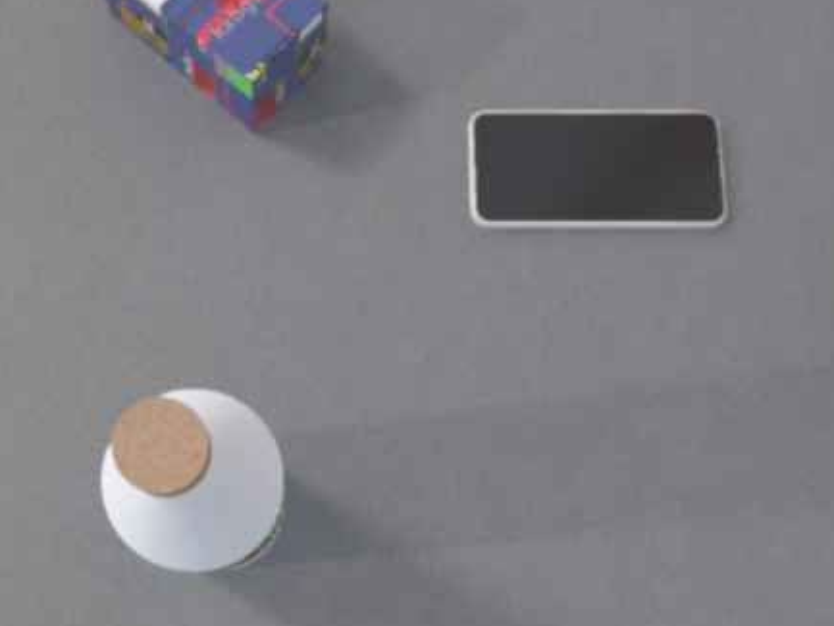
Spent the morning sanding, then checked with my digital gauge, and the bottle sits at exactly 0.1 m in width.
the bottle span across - 0.1 m
